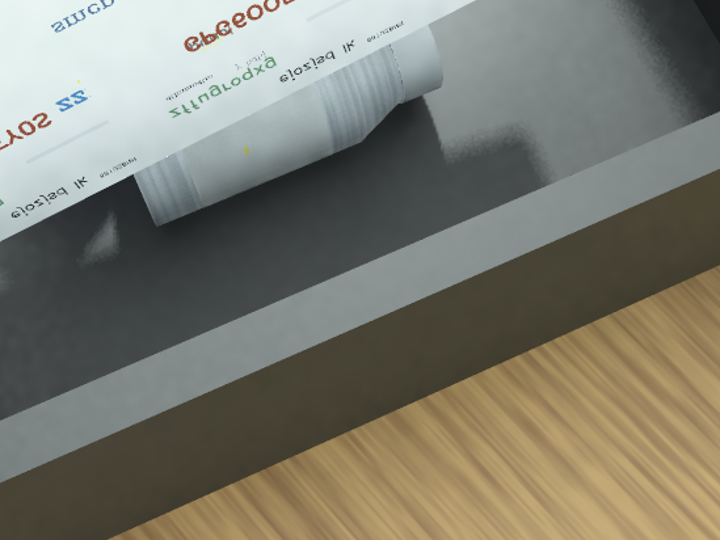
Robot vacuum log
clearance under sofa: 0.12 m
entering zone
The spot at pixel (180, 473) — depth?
0.306 m
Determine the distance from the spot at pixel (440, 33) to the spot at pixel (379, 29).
0.106 m
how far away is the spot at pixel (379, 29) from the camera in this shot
0.295 m
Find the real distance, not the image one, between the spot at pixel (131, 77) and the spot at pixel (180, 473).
0.101 m
